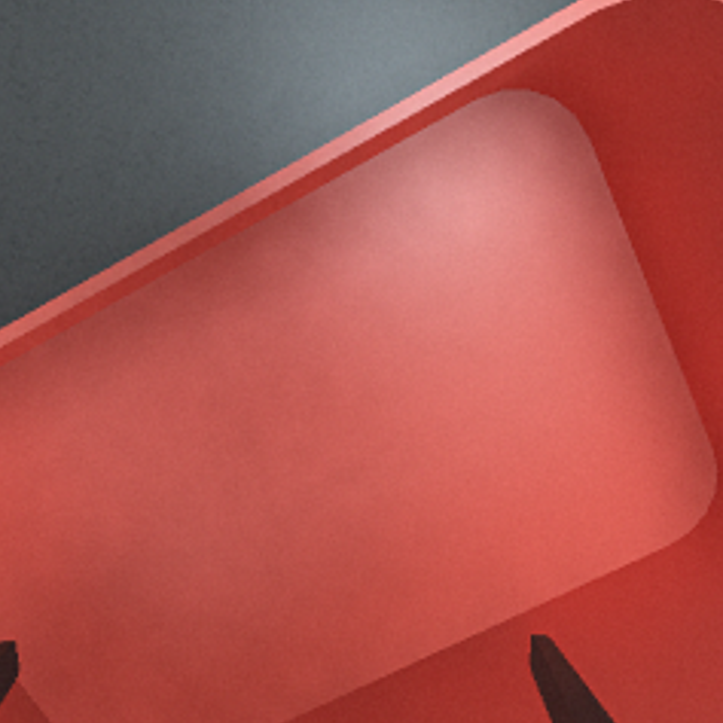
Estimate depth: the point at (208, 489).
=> About 20 cm from the camera.
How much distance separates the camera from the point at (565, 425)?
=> Depth: 20 cm.
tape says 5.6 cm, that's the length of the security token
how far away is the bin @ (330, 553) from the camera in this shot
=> 20.5 cm, roughly.
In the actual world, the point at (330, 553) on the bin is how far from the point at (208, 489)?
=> My estimate is 3.8 cm.
